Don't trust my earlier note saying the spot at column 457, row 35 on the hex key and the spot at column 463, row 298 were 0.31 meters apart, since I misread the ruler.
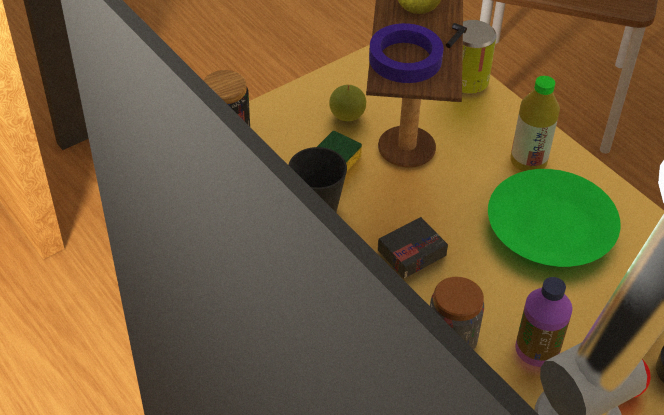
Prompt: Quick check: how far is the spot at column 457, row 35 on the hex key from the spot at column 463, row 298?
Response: approximately 0.42 meters

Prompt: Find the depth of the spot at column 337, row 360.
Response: approximately 1.25 meters

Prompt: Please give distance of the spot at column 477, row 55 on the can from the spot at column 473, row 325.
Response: approximately 0.55 meters

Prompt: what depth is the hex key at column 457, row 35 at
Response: approximately 1.63 meters

